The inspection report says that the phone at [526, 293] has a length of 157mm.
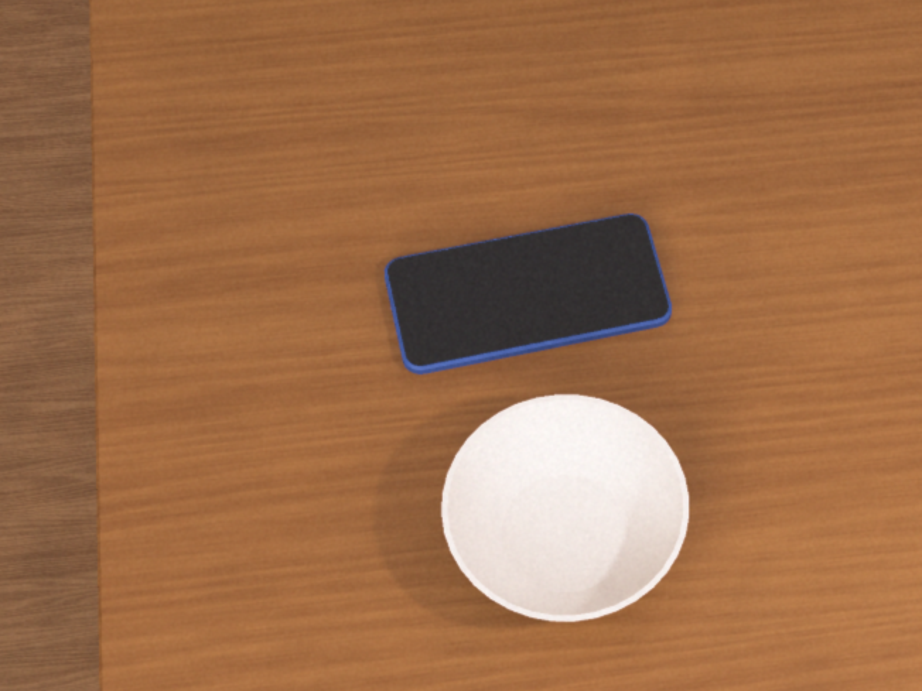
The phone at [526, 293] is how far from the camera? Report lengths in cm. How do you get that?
Physical size ≈ 15.7 cm (as stated)
Edge pixels: (394, 318), (659, 266)
Size in pixels = sqrt((659 - 394)^2 + (318 - 266)^2) = 270 px
Focal length ≈ 2140 px
Depth = focal length * physical size / size in pixels = 2140 * 15.7 / 270 = 124.4 cm
